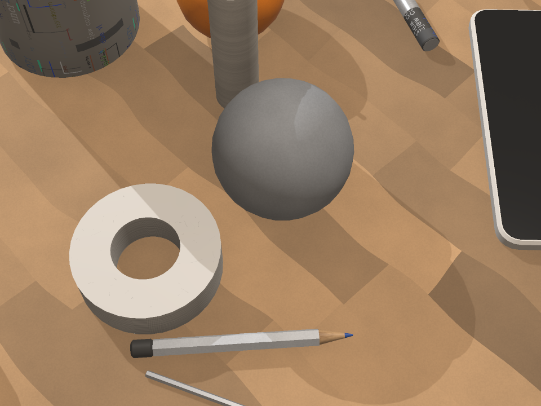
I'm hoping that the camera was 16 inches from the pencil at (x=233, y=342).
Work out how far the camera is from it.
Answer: About 14.4 inches
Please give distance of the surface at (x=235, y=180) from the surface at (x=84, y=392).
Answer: About 4.5 inches
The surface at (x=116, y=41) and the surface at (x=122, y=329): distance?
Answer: About 6.3 inches
